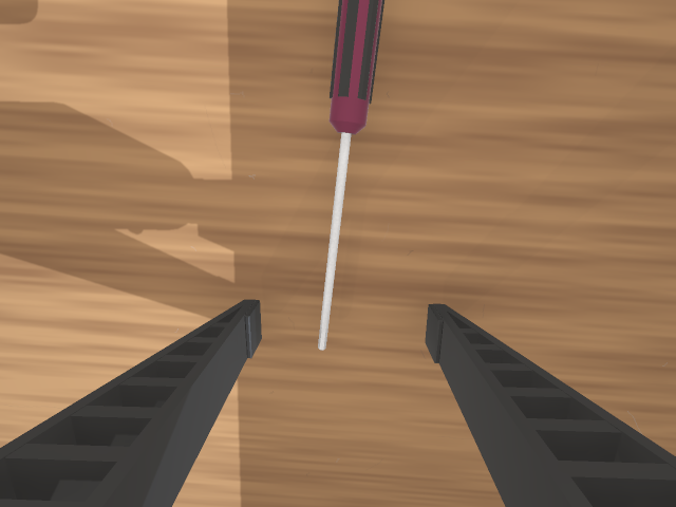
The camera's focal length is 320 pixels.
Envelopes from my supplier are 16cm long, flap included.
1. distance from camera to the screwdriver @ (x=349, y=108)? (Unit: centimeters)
10
